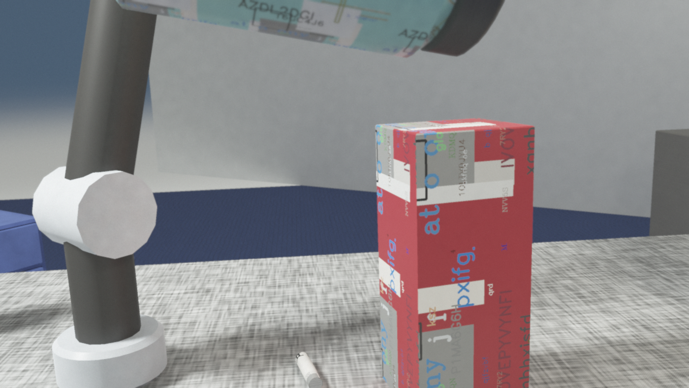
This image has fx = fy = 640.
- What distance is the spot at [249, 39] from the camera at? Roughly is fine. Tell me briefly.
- Roughly 202 inches from the viewpoint.
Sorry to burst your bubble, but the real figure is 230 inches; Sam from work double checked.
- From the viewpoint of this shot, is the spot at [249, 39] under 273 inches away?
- yes
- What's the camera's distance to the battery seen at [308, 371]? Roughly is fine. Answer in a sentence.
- That's 21 inches.
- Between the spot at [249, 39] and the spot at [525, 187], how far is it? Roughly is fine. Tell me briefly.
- 223 inches
